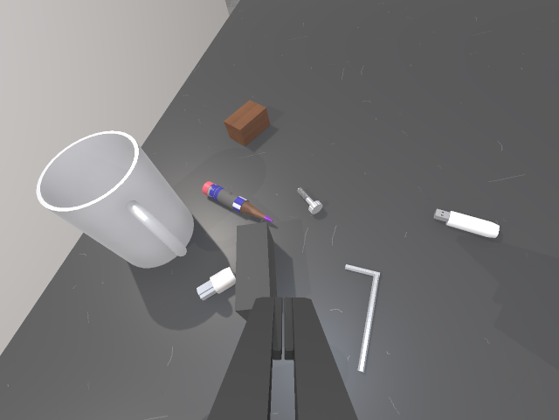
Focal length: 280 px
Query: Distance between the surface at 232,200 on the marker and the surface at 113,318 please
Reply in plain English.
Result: approx 16.1 cm
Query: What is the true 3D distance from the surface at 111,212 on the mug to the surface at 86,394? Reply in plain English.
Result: Close to 15.9 cm.
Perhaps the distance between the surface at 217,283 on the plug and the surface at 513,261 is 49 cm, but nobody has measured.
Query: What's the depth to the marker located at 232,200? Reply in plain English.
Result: Approximately 30.7 cm.
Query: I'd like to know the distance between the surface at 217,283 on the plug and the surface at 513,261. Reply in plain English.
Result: About 26.1 cm.
